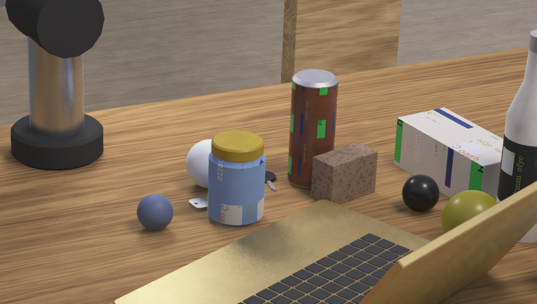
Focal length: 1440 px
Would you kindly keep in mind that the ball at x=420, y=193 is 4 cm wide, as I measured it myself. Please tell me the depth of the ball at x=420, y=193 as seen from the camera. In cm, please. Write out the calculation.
Physical size = 4.0 cm (given)
Edge pixels: (402, 193), (439, 193)
Size in the image = 439 − 402 = 37 px
Distance from the camera = focal length × physical size / size in the image = 1440 × 4.0 / 37 = 155.7 cm
